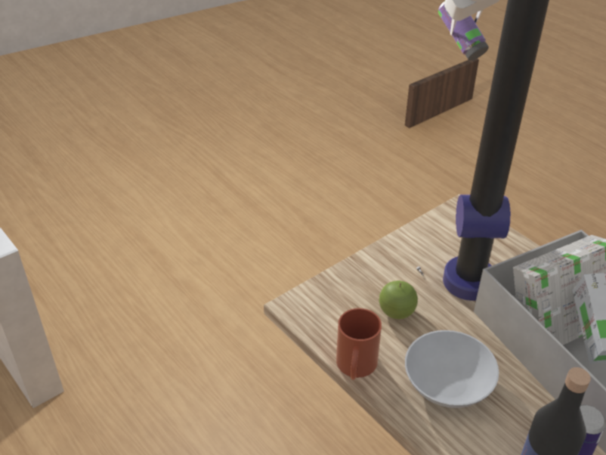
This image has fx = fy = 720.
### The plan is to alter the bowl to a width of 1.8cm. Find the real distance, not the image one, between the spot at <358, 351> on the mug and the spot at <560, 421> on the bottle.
The segment joining the spot at <358, 351> on the mug and the spot at <560, 421> on the bottle has a length of 38.3cm.

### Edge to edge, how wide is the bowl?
For the bowl, the width is 16.7cm.

